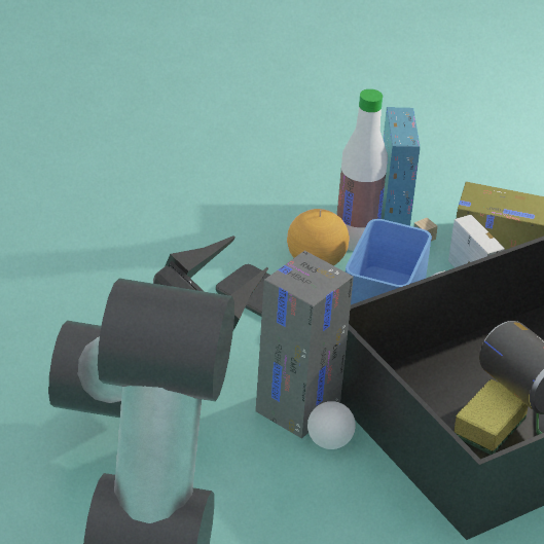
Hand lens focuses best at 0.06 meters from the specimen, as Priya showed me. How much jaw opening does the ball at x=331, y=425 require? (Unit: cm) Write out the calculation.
Distance ≈ 220.6 cm
Opposite edges: (314, 442), (348, 408)
Size in the image = √((348 - 314)² + (442 - 408)²) = 48 px
Focal length ≈ 1870 px
Real size = distance × size in the image / focal length = 220.6 × 48 / 1870 = 5.7 cm
